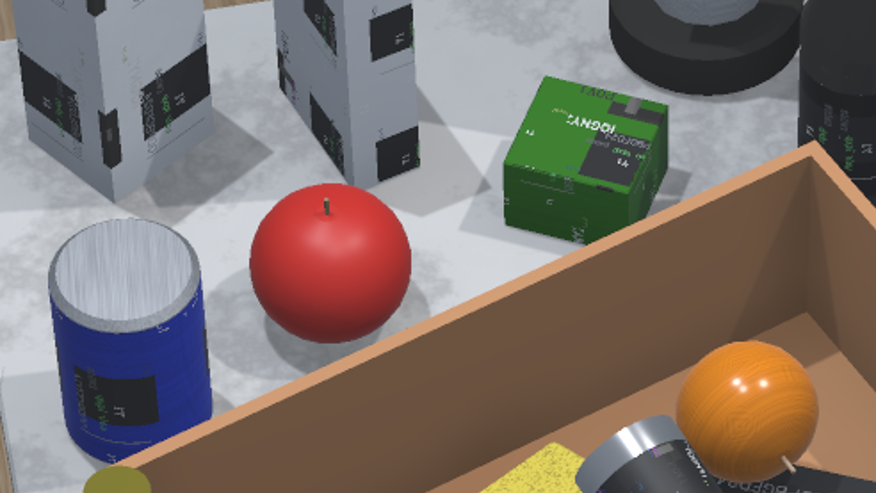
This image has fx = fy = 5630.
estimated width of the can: 0.07 m.
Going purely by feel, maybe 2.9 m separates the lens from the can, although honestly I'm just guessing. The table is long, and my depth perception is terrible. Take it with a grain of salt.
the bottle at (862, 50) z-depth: 2.79 m.
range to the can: 2.72 m.
